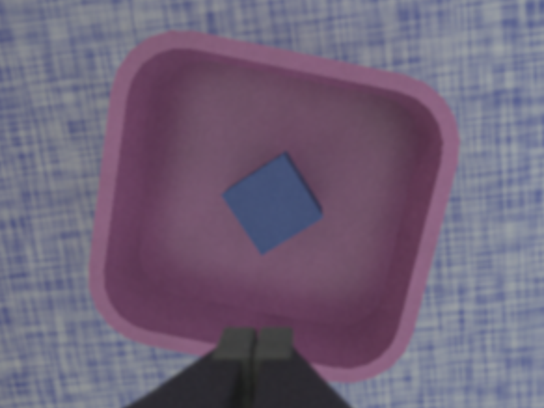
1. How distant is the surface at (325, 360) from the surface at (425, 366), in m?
approx. 0.087 m
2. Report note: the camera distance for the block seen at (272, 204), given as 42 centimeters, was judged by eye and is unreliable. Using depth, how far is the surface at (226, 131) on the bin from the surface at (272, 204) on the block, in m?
approx. 0.058 m
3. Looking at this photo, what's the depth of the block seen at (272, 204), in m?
approx. 0.28 m
